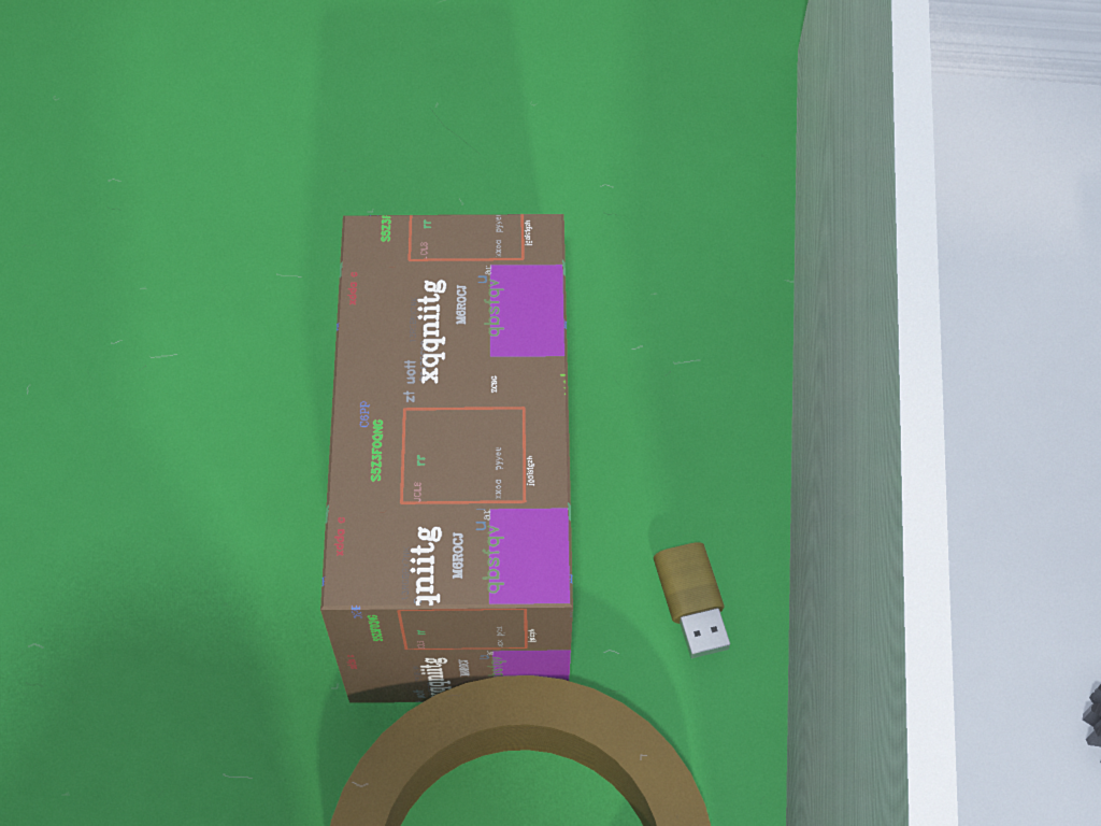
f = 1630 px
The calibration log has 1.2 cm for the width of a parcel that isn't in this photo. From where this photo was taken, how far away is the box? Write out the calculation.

True size ≈ 6.4 cm
Opposite edges: (329, 459), (569, 457)
Size in pixels = √((569 − 329)² + (459 − 457)²) = 240 px
Distance = focal length × true size ÷ size in pixels = 1630 × 6.4 ÷ 240 = 43.5 cm
